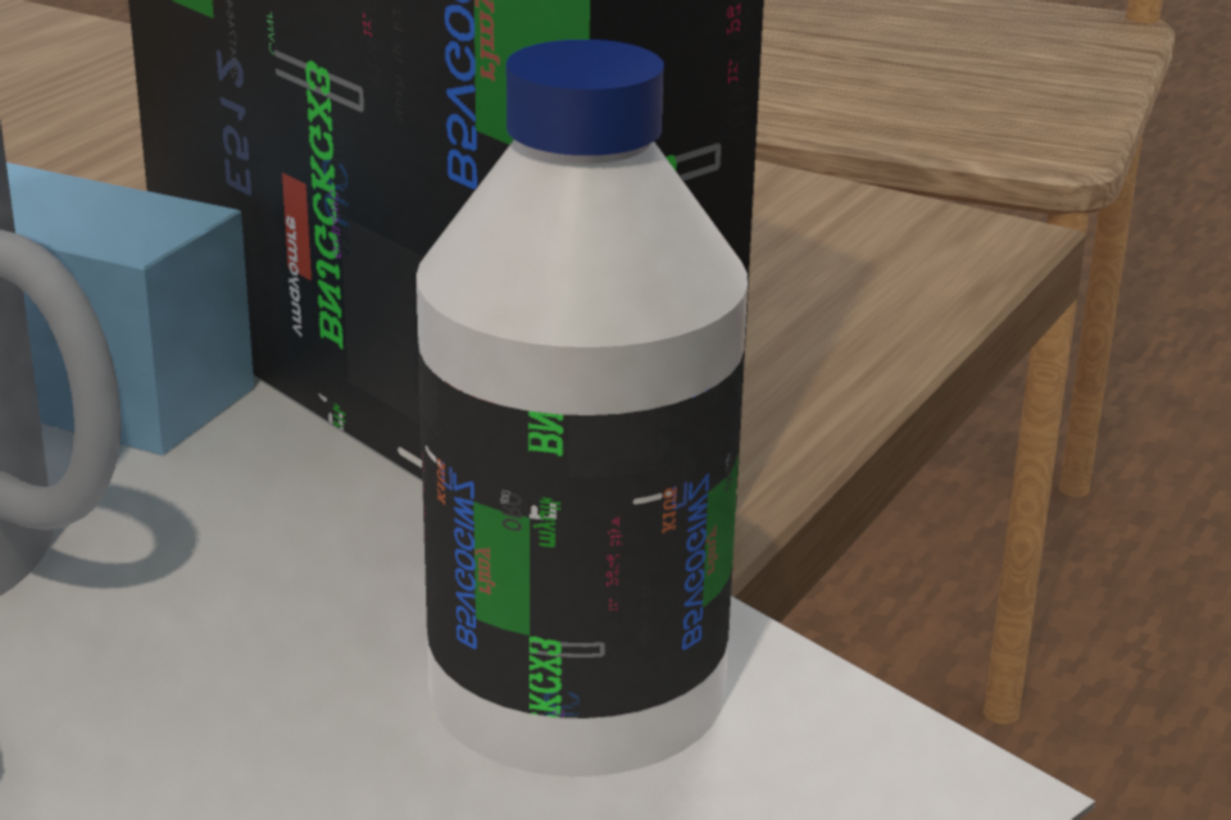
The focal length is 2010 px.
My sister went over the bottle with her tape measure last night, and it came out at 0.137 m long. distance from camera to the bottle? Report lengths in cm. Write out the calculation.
Real span = 13.7 cm (given)
Edge pixels: (582, 40), (582, 775)
Apparent span = 775 - 40 = 735 px
Distance from the camera = focal length * real span / apparent span = 2010 * 13.7 / 735 = 37.5 cm
